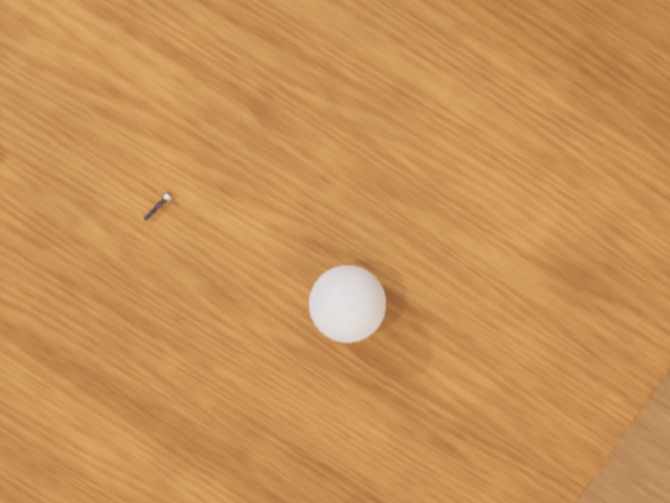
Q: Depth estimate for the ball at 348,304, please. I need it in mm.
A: 389 mm.
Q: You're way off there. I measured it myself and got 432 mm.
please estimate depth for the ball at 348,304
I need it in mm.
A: 432 mm.
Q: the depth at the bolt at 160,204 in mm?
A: 474 mm.
